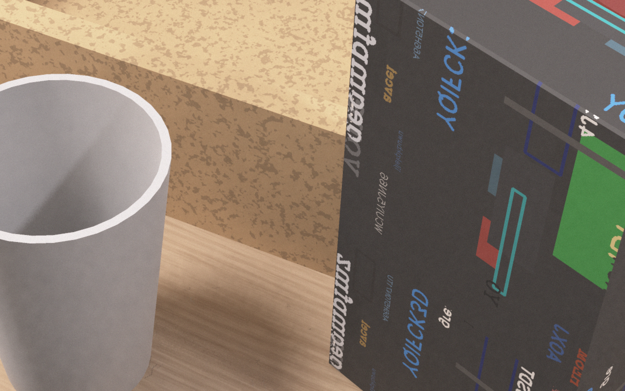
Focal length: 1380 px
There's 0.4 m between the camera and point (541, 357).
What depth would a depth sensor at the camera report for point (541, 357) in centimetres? 40 cm.
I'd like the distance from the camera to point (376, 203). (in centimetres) 42.1 cm.
